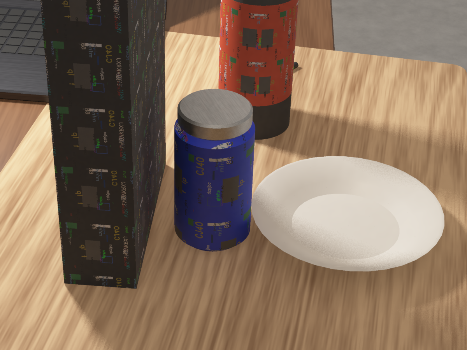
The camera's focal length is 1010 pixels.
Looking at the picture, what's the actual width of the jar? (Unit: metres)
0.066

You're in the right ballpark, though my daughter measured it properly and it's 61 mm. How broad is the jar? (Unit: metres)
0.061

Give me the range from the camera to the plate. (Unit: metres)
0.854

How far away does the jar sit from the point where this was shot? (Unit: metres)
0.76

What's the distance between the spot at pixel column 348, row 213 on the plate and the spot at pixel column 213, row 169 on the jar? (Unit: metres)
0.151

